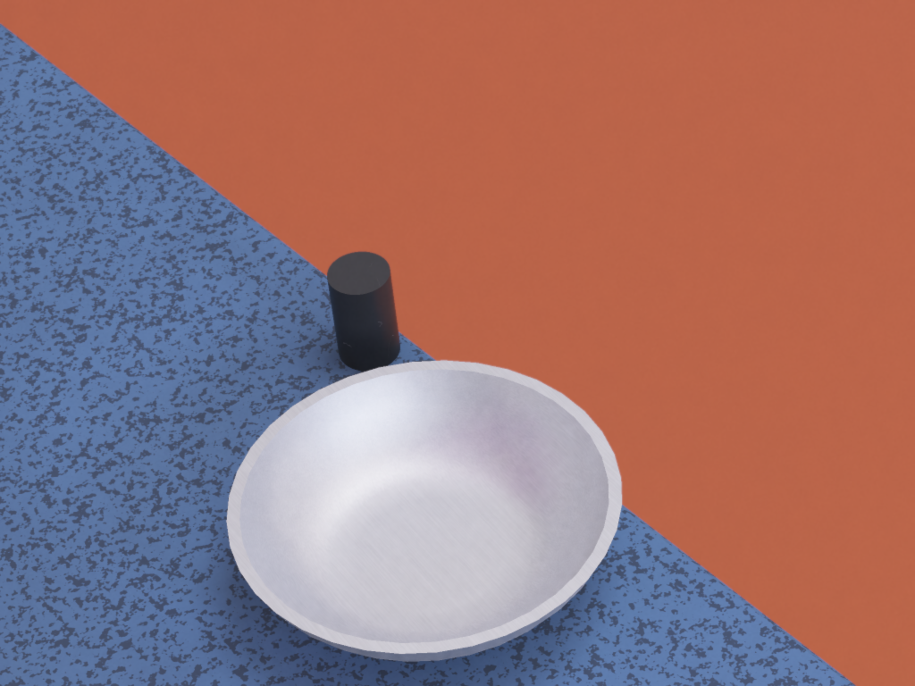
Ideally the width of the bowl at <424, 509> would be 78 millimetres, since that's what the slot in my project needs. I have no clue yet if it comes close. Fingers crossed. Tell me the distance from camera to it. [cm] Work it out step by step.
Real span ≈ 9.0 cm
Opposite edges: (228, 511), (619, 511)
Apparent span = 619 − 228 = 391 px
Focal length ≈ 2880 px
Distance from the camera = focal length × real span / apparent span = 2880 × 9.0 / 391 = 66.3 cm
